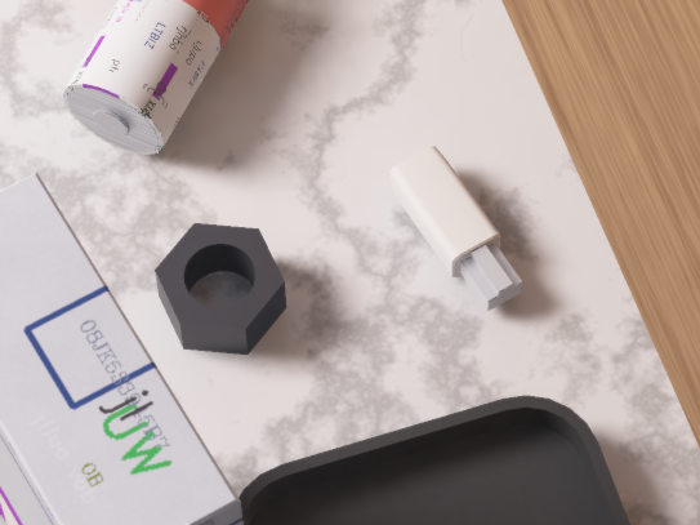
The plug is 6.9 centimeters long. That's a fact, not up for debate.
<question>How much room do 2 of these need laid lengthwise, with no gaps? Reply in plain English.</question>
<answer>That comes to 13.8 centimeters.</answer>
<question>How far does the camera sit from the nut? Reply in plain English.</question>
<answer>114.7 centimeters from the camera.</answer>
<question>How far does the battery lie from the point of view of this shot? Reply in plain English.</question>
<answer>The depth is 115 centimeters.</answer>
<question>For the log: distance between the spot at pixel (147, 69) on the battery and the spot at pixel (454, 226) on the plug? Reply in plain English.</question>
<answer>It comes to 13.3 centimeters.</answer>
